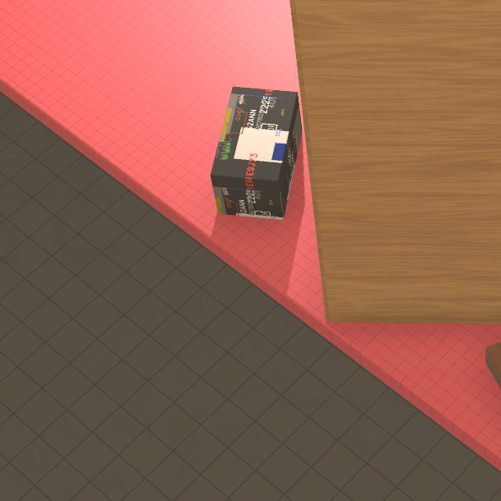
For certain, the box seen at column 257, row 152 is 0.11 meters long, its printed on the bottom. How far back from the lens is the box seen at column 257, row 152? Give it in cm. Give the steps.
True size = 11.0 cm (as stated)
Edge pixels: (243, 216), (270, 89)
Size in pixels = √((270 - 243)² + (216 - 89)²) = 130 px
Focal length ≈ 1540 px
Distance from the camera = focal length × true size / size in pixels = 1540 × 11.0 / 130 = 130.3 cm
